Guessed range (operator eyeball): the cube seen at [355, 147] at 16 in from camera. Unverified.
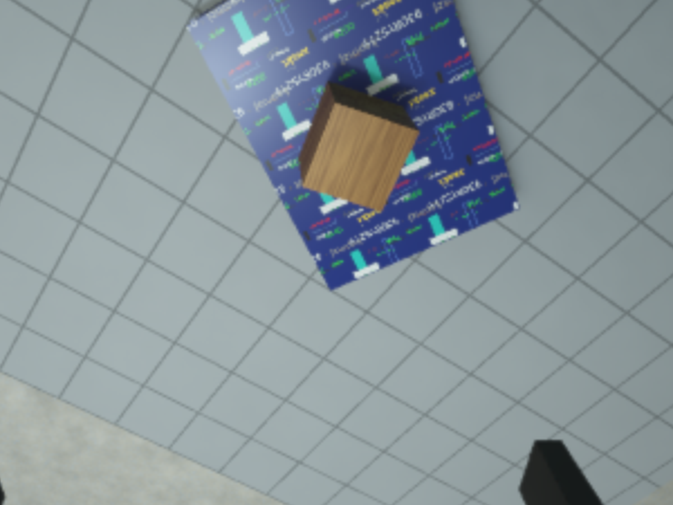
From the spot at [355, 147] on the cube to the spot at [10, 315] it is 12 in.
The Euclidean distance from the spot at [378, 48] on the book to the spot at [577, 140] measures 6 in.
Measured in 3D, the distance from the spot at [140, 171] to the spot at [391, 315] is 8 in.
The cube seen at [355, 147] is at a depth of 14 in.
